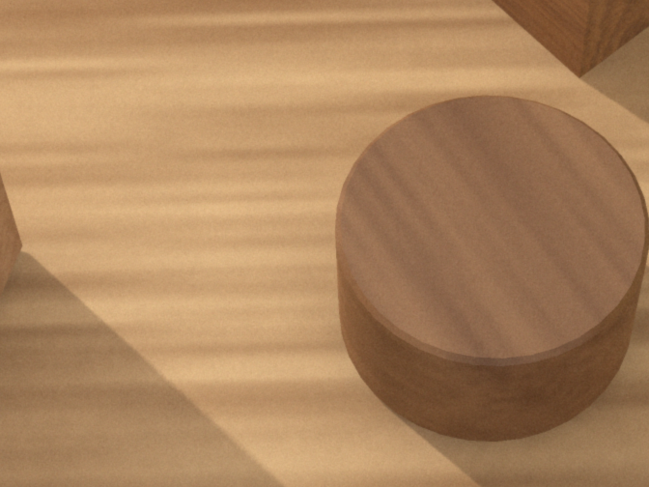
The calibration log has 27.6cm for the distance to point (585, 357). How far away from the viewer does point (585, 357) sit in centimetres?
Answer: 27.6 cm
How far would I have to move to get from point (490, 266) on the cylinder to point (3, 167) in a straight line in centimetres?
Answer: 8.3 cm
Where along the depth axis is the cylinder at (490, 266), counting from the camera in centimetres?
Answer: 27.7 cm
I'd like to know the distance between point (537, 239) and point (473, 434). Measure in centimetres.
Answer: 3 cm
